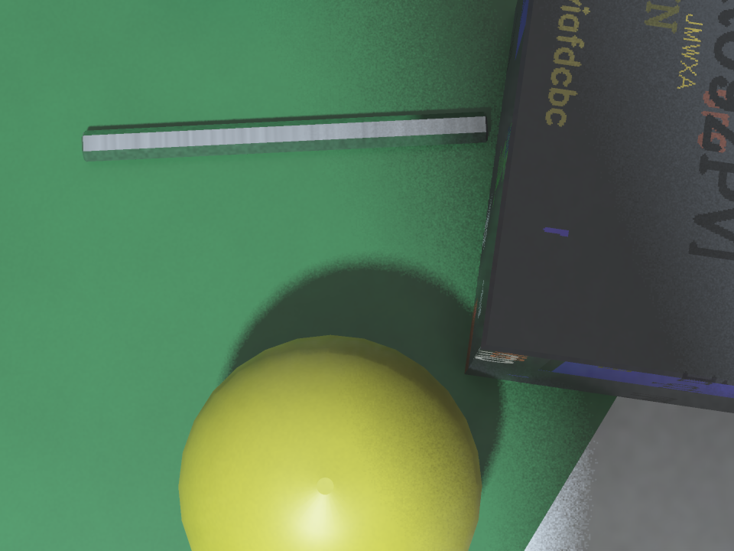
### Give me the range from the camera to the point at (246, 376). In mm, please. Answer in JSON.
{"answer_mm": 316}

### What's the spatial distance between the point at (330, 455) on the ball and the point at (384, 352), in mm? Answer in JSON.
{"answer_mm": 28}

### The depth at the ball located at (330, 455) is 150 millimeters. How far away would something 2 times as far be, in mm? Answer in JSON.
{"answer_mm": 300}

